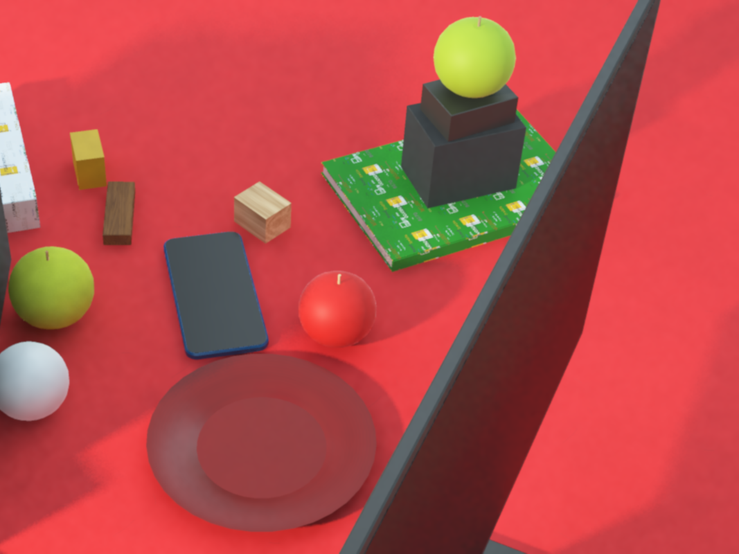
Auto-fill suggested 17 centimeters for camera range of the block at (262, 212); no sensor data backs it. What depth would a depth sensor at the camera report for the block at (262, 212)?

Its depth is about 139 centimeters.

